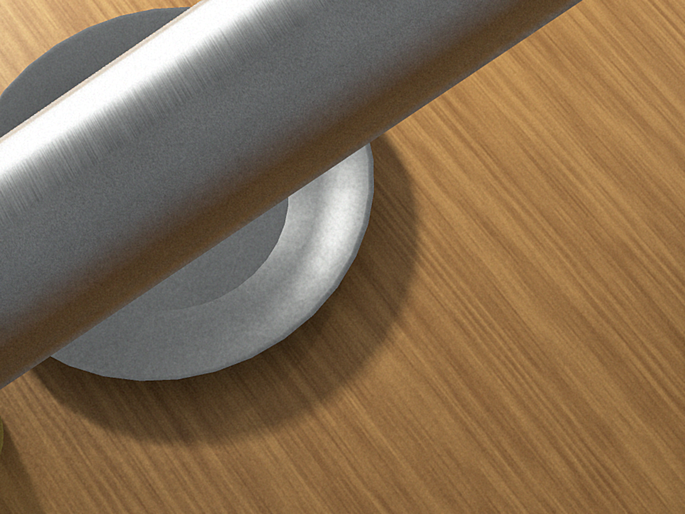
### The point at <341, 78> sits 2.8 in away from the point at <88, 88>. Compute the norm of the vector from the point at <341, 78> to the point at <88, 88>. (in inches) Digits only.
2.8

